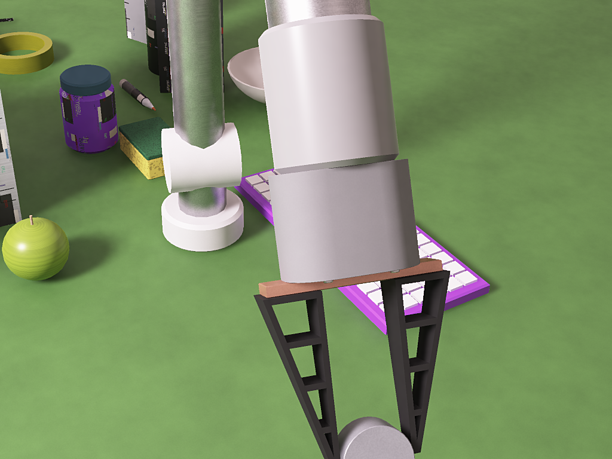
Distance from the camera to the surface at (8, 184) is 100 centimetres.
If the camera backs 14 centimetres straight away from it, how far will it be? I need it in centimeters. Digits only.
114

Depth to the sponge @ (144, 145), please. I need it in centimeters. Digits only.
111.8

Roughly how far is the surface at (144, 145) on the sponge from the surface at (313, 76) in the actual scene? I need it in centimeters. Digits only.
71

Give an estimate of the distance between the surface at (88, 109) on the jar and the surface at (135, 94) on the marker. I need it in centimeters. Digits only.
16.8

